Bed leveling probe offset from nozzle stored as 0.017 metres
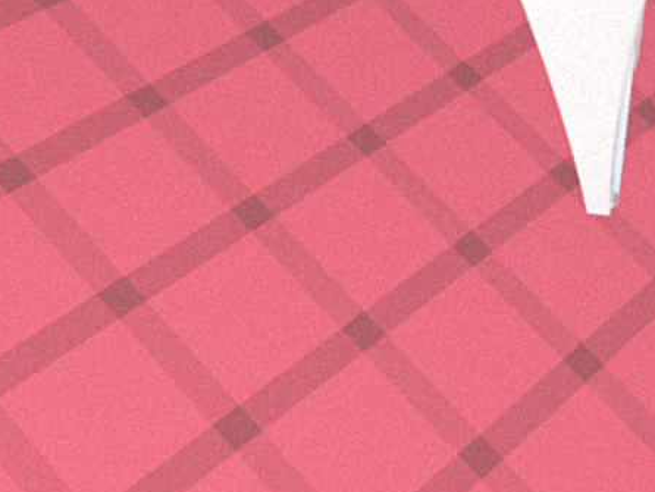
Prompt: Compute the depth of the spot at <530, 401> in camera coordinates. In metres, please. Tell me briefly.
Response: Roughly 0.367 metres.

